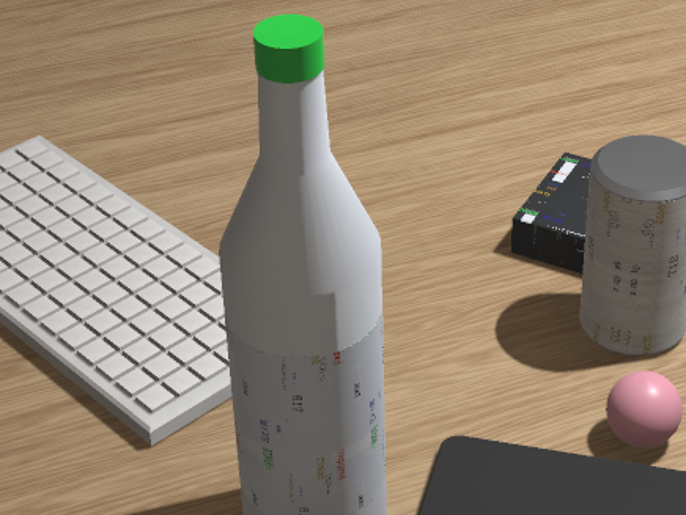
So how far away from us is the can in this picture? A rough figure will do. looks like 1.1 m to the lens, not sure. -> ~0.93 m
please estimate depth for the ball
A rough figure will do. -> ~0.89 m
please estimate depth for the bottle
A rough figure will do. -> ~0.74 m
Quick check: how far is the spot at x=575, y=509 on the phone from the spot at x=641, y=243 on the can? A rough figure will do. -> ~0.16 m
